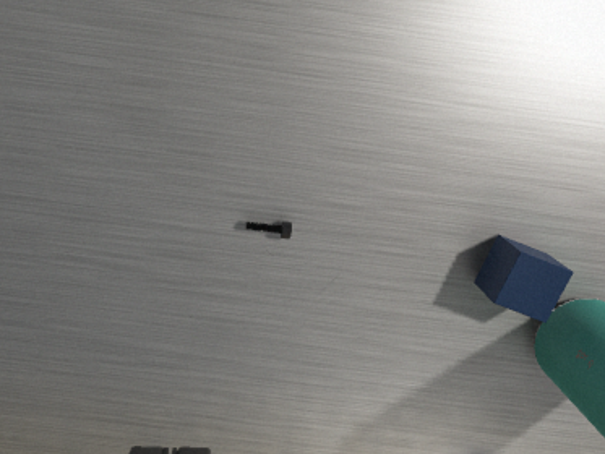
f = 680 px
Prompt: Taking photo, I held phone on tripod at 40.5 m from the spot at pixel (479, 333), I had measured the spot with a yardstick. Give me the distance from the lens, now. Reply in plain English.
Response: About 40.5 cm, going by the photo. Is 40.5 m a typo?

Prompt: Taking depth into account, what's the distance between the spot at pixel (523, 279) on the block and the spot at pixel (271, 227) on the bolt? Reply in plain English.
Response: Straight line: 13.1 cm.

